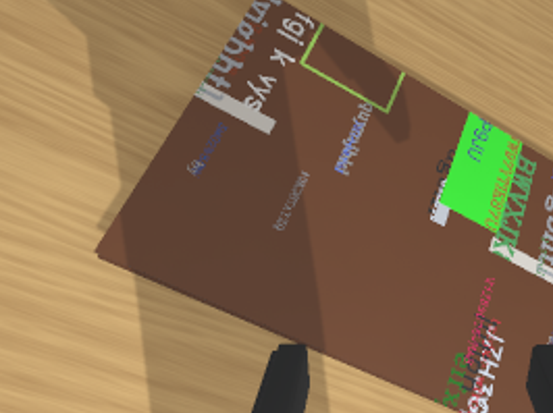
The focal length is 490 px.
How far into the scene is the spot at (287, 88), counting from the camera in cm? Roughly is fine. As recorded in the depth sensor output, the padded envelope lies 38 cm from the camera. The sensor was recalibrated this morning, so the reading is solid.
24

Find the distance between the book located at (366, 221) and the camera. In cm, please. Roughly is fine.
22

